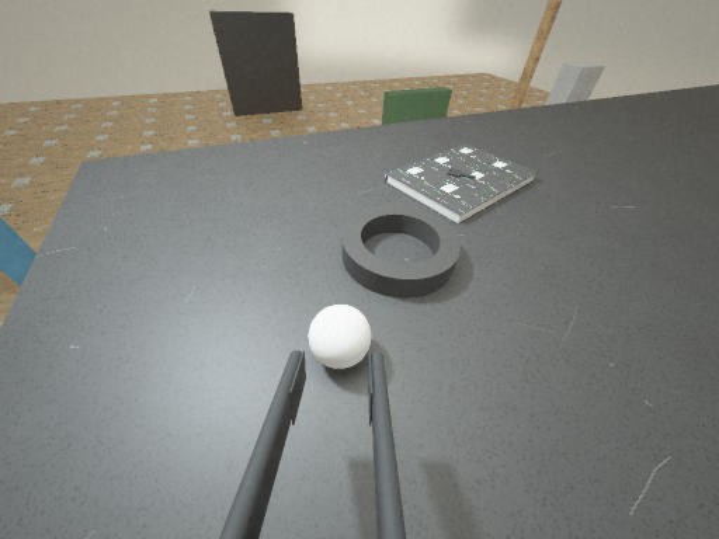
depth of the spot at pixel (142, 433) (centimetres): 17
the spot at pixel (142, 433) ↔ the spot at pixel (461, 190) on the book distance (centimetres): 38
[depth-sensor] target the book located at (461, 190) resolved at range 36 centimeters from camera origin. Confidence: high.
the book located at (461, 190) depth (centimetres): 36
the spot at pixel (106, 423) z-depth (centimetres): 17
